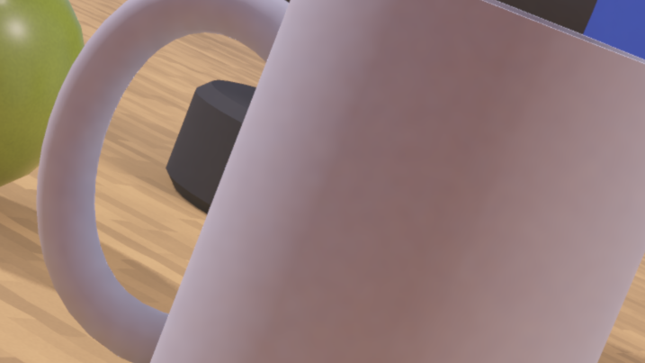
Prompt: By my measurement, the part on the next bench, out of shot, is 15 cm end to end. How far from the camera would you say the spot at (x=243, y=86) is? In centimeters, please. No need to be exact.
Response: 64 cm

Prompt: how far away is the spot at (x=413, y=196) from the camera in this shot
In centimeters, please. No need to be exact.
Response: 27 cm

